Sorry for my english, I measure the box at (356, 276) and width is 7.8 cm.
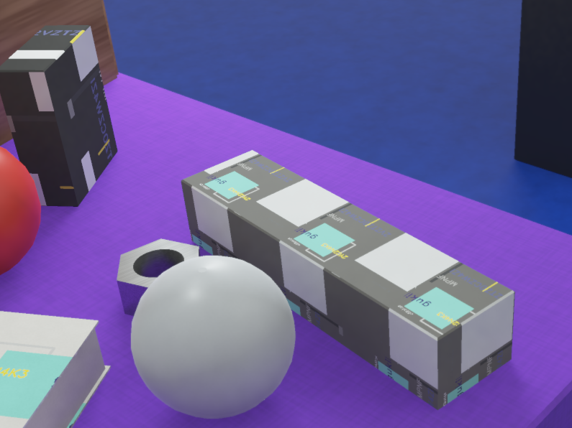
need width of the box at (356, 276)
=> 7.8 cm.
